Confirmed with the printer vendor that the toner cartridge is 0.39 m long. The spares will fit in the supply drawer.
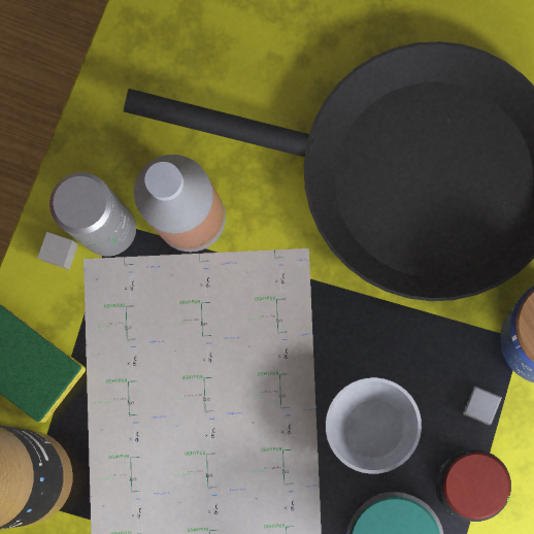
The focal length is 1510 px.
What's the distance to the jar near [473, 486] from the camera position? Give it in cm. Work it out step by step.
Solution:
Actual size ~ 6.4 cm
Opposite edges: (435, 485), (510, 485)
Apparent size = 510 - 435 = 75 px
Distance = focal length * actual size / apparent size = 1510 * 6.4 / 75 = 128.9 cm
